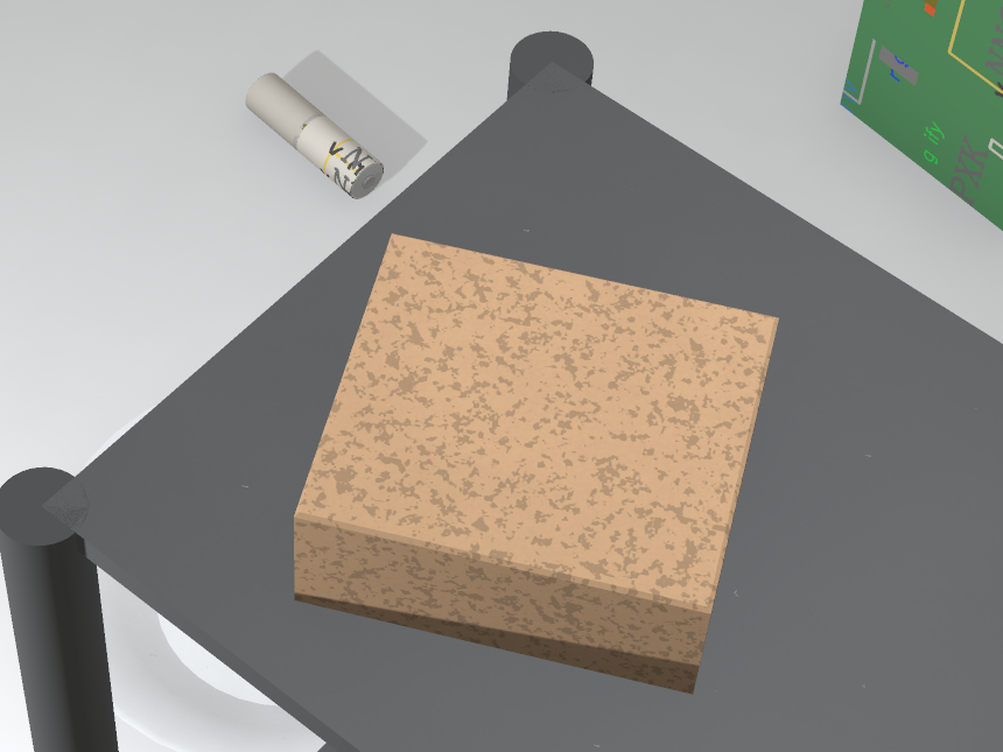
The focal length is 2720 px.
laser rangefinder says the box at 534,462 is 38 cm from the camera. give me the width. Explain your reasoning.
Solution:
Distance from the camera = 38.0 cm, as given
Opposite edges: (330, 412), (734, 505)
Apparent span = √((734 − 330)² + (505 − 412)²) = 415 px
Real span = distance from the camera × apparent span / focal length = 38.0 × 415 / 2720 = 5.8 cm
